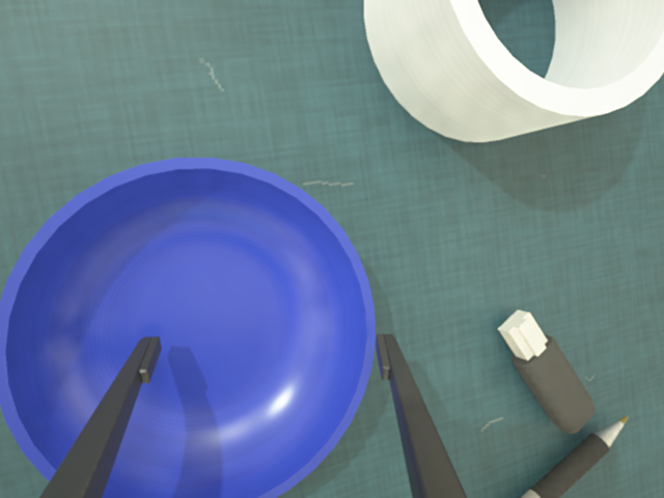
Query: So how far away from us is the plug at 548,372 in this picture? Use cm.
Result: 19cm
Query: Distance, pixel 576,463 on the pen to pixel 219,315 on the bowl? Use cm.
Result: 16cm
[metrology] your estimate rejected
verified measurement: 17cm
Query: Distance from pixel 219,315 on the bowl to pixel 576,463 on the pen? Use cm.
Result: 17cm
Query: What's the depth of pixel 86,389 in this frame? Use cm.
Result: 14.7cm
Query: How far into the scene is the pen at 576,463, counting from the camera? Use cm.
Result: 21.6cm
